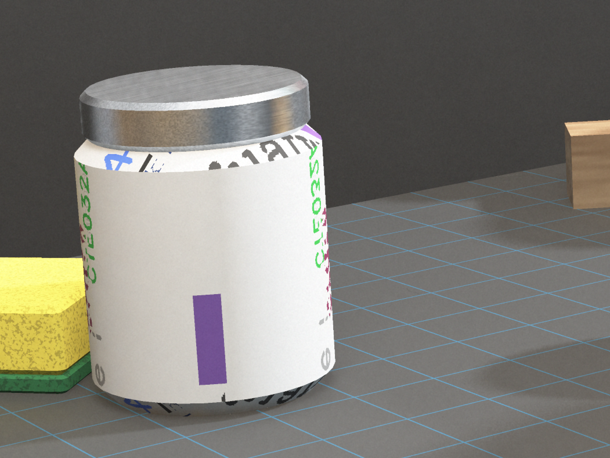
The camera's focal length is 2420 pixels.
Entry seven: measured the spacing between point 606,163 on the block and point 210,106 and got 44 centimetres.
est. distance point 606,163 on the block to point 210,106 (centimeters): 44
